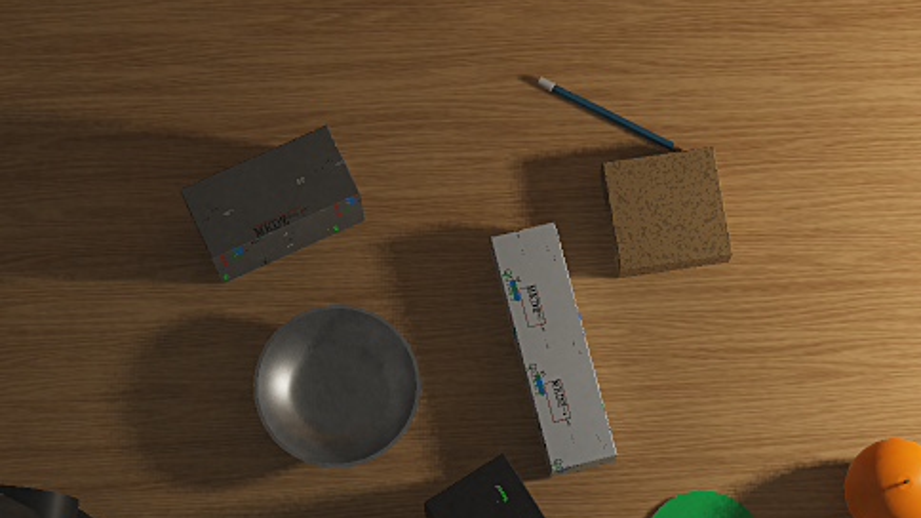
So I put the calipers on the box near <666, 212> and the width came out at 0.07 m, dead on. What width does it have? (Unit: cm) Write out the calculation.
Real size = 7.0 cm (given)
So the width is 7.0 cm.
